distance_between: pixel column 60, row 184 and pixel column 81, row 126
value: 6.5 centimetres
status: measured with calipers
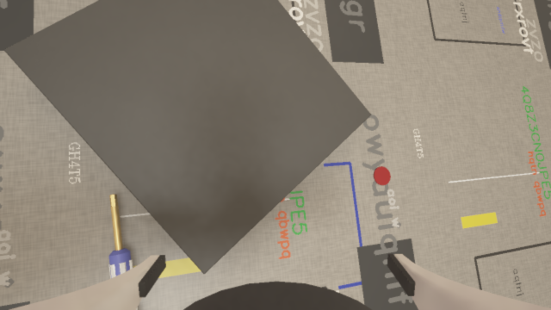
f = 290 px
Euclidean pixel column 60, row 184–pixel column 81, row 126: 6.5 centimetres
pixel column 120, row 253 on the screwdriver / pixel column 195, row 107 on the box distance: 13.4 centimetres
